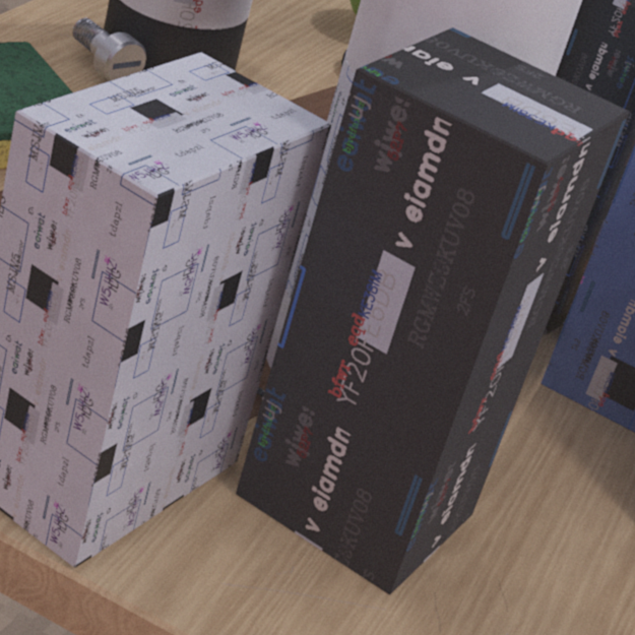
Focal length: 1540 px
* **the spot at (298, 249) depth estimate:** 697 millimeters
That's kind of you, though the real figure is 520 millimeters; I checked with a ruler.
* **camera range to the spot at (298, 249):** 520 millimeters
